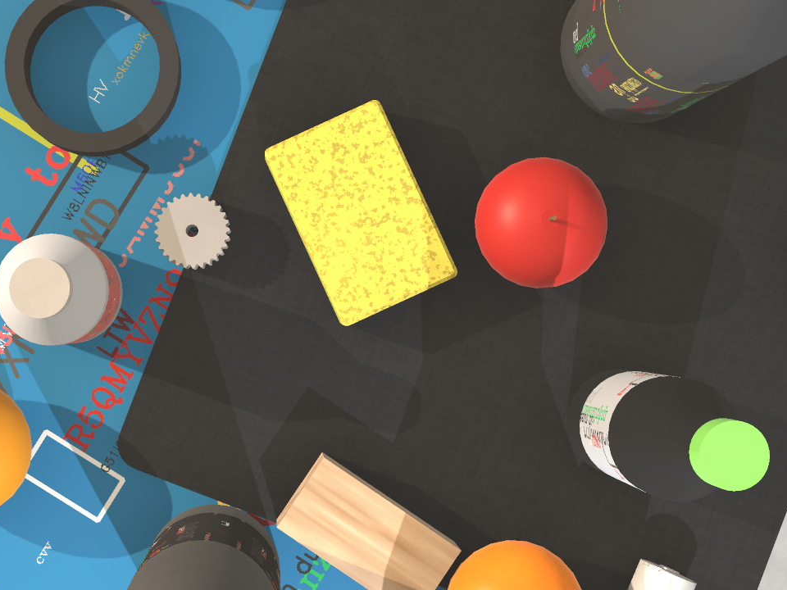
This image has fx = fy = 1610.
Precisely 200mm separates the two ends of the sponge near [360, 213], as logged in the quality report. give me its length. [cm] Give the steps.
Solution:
Physical size = 20.0 cm (as stated)
Answer: 20.0 cm
